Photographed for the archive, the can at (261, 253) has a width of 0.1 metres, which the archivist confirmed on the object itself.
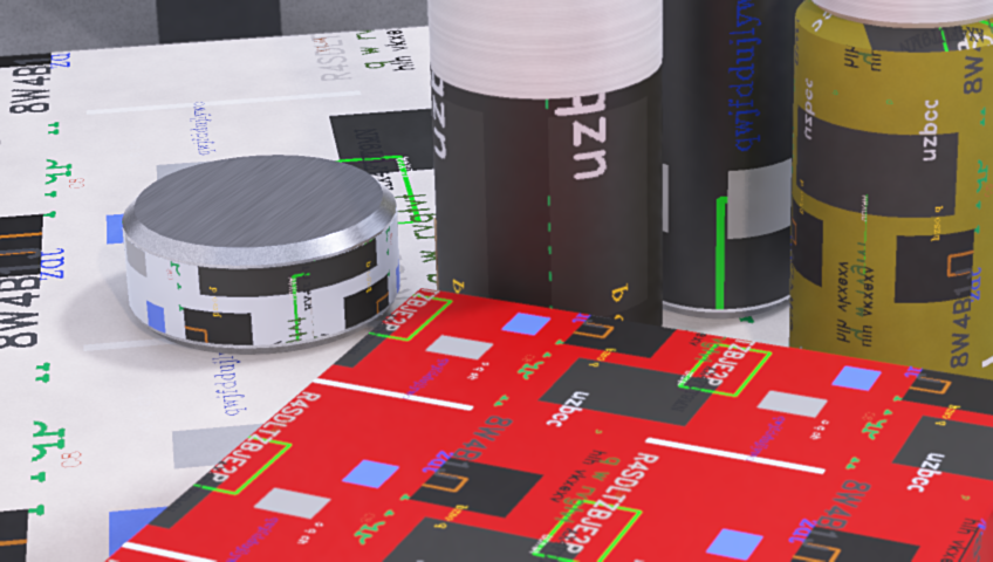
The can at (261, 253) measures 0.1 metres across.
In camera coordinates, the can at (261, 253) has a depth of 0.92 metres.
